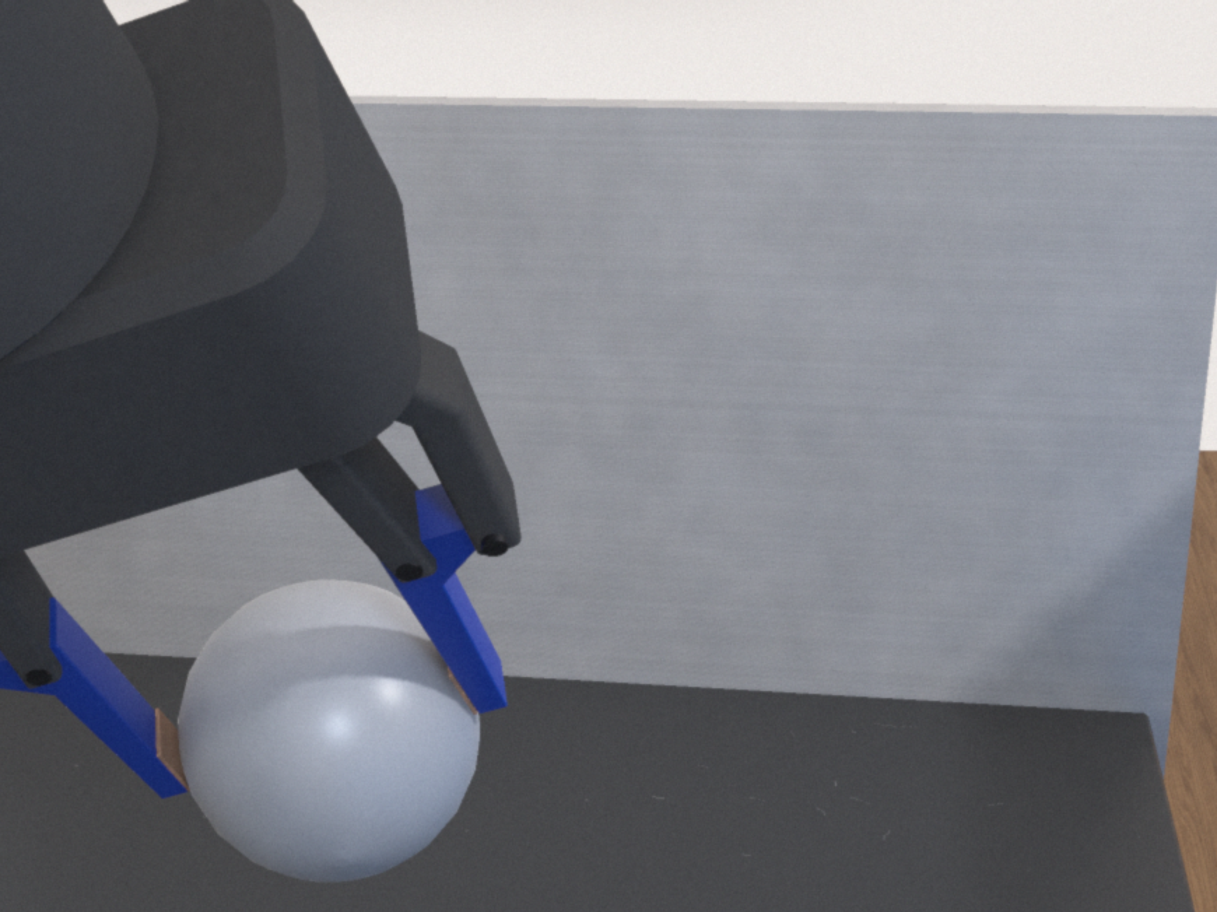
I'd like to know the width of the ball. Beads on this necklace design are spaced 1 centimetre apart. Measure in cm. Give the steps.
Distance from the camera: about 44.6 cm
Endpoints: (202, 812), (441, 657)
Size in the image = sqrt((441 - 202)^2 + (812 - 657)^2) = 285 px
Focal length: about 2450 px
Physical size = distance from the camera * size in the image / focal length = 44.6 * 285 / 2450 = 5.2 cm
